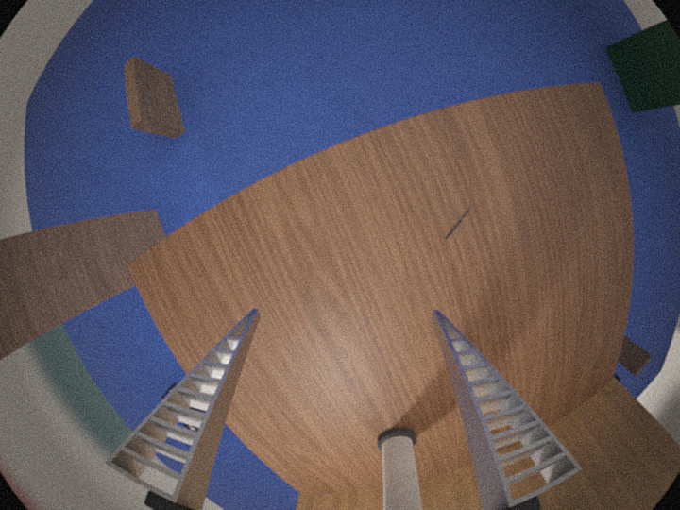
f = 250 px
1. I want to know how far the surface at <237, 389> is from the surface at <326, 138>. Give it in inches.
46.5 in
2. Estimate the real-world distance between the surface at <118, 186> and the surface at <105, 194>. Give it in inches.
8.8 in
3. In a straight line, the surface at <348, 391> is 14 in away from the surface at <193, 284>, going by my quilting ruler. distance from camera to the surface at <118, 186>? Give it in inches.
53.4 in
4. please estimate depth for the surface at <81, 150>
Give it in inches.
51.5 in
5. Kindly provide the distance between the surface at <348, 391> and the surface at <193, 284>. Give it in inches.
14 in
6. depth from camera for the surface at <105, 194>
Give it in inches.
54.4 in
